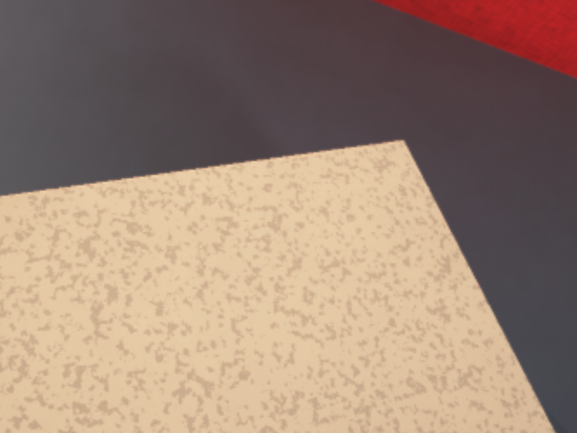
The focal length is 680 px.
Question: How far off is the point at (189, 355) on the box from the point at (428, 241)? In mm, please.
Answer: 105 mm.

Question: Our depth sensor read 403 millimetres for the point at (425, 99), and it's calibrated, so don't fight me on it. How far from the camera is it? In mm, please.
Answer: 403 mm.

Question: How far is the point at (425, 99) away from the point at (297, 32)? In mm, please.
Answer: 84 mm.

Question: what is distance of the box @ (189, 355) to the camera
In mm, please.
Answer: 204 mm.

